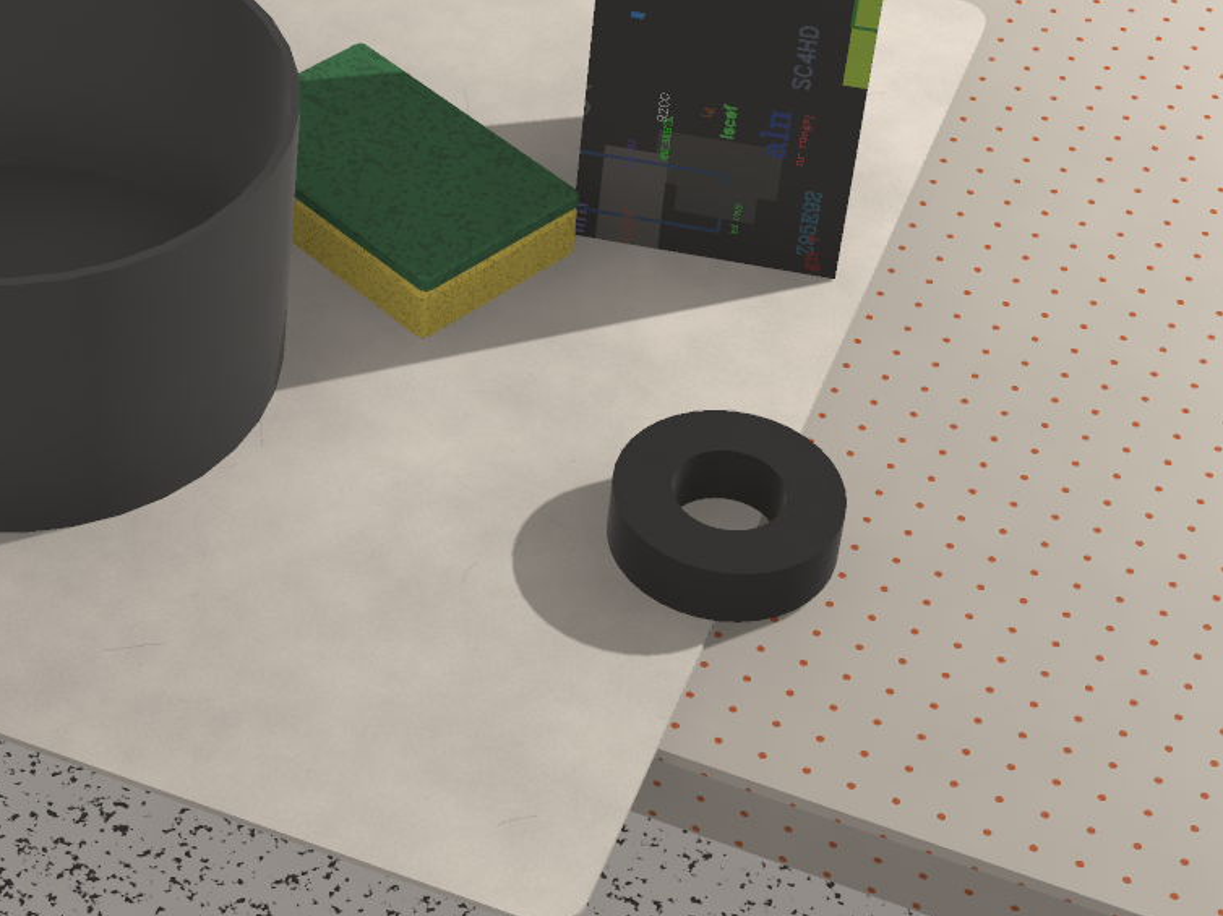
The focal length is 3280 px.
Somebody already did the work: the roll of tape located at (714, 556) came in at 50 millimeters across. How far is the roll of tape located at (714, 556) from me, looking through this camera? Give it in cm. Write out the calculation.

Actual size = 5.0 cm, as given
Edge pixels: (610, 496), (841, 535)
Size in the image = √((841 − 610)² + (535 − 496)²) = 234 px
Distance from the camera = focal length × actual size / size in the image = 3280 × 5.0 / 234 = 70.1 cm
